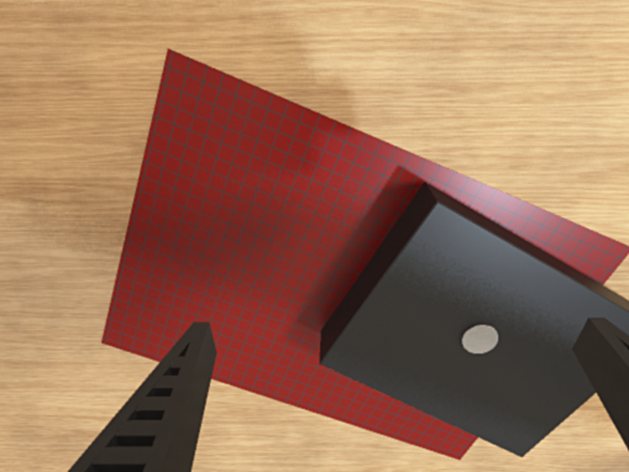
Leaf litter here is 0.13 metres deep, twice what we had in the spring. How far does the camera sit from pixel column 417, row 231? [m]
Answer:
0.21
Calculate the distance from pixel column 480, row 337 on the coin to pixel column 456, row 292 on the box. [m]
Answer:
0.033
